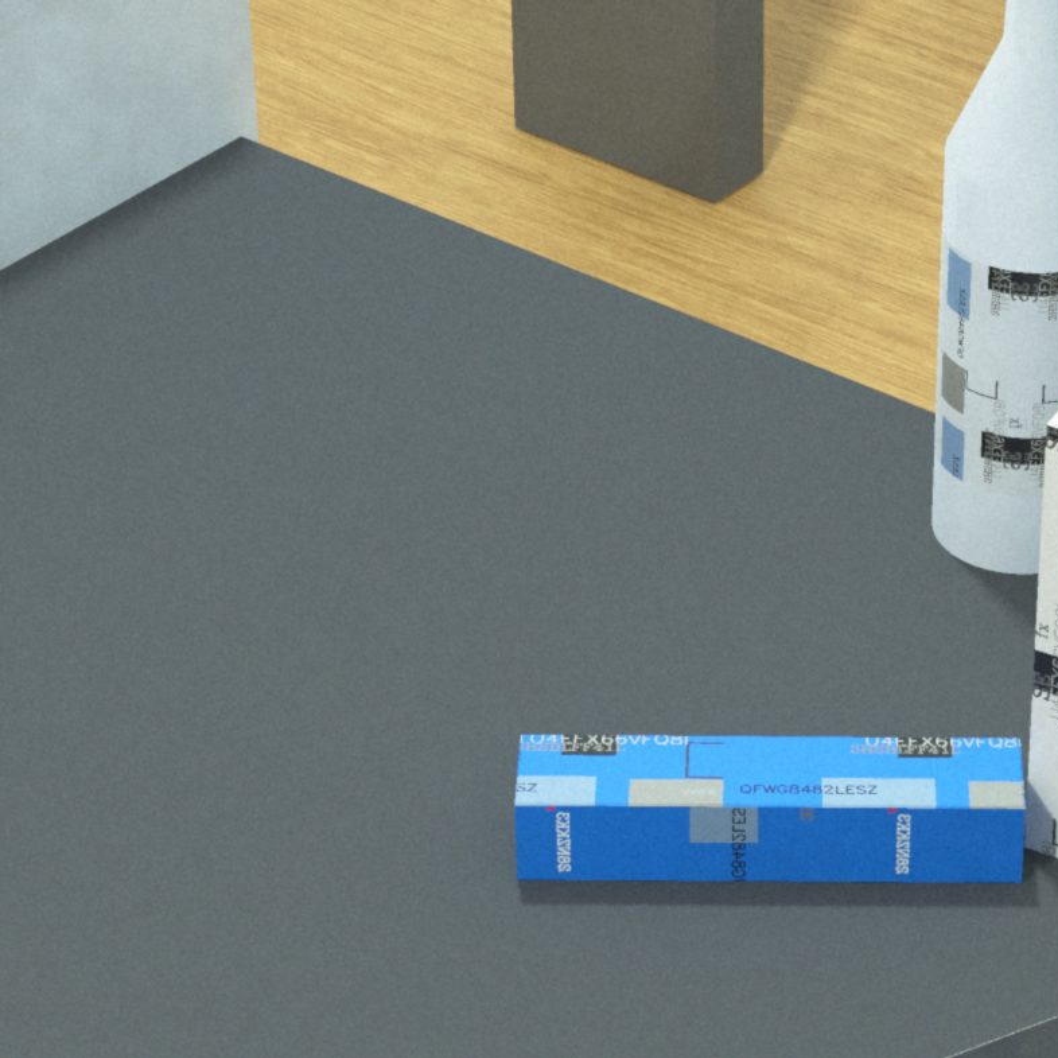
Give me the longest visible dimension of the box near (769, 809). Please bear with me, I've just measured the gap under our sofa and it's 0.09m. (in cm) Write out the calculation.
Distance ≈ 160.2 cm
Opposite edges: (514, 807), (1024, 811)
Size in the image = sqrt((1024 - 514)^2 + (811 - 807)^2) = 510 px
Focal length ≈ 4190 px
Actual size = distance * size in the image / focal length = 160.2 * 510 / 4190 = 19.5 cm
